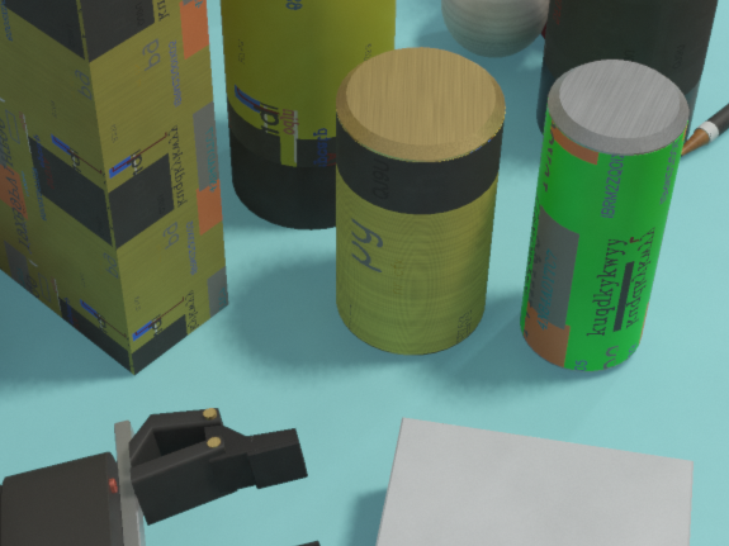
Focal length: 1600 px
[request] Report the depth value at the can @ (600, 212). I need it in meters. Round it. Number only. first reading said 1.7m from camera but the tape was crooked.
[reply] 0.61
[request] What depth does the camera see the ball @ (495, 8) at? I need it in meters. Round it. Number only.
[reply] 0.78
